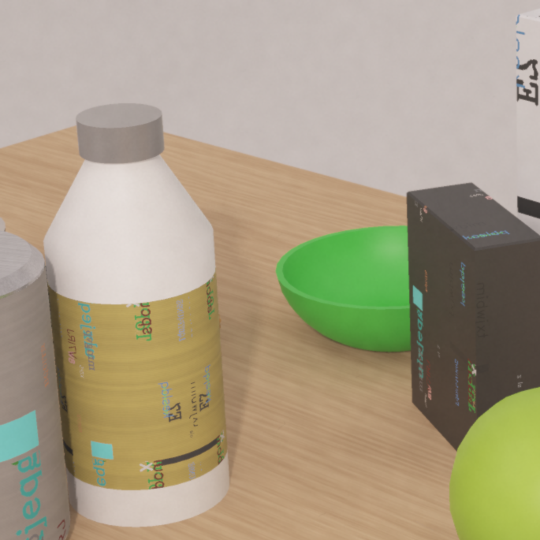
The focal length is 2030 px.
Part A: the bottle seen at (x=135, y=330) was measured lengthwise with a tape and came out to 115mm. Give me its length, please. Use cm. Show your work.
Actual size ≈ 11.5 cm (given)
There's nothing to calculate: the length is 11.5 cm.
